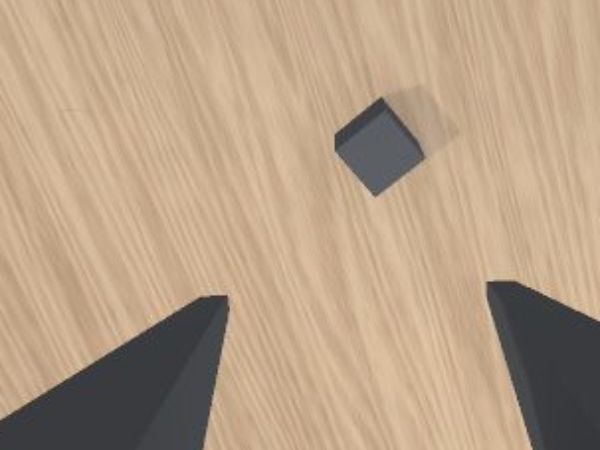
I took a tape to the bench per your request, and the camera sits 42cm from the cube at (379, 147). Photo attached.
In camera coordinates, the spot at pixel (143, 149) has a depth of 46.7cm.
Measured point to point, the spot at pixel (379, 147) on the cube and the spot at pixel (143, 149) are 15.2cm apart.
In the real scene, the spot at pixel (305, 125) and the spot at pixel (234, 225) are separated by 8.2cm, point to point.
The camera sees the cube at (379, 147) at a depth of 42cm.
